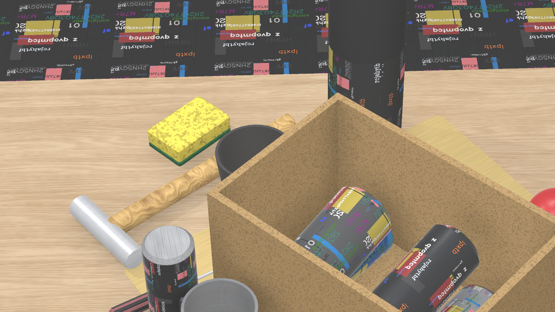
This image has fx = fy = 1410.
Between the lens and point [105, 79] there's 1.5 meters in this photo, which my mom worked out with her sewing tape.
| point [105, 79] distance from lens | 1.5 meters |
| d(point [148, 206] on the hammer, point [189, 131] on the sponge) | 0.11 meters |
